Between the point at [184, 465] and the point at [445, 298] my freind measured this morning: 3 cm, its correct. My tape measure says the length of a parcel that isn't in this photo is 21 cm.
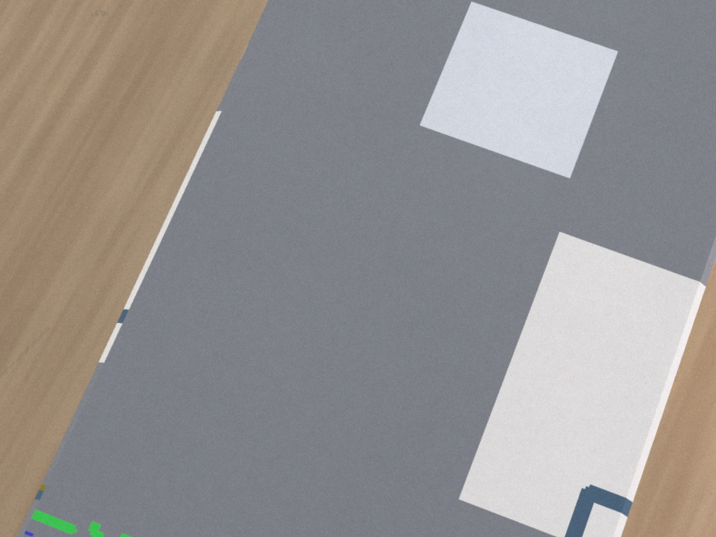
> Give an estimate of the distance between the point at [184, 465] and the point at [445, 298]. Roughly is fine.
3 cm
